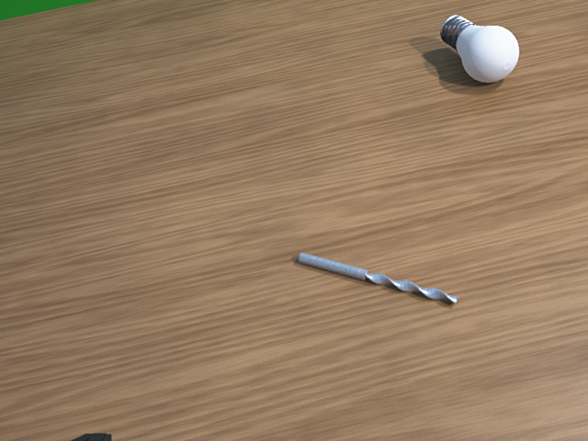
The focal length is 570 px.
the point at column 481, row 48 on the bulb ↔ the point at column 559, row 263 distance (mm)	128
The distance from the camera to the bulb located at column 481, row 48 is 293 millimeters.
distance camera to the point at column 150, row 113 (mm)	339
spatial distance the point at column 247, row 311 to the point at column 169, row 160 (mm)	113
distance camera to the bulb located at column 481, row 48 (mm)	293
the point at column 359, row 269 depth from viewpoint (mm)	230
